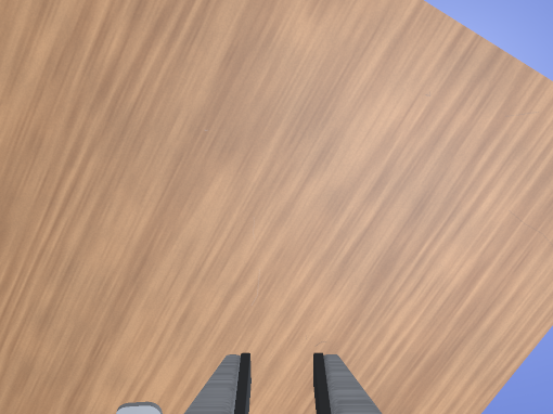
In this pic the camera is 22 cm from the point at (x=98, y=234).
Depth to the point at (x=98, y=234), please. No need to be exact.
22 cm.
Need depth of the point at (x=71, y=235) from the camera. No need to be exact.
Approx. 22 cm.
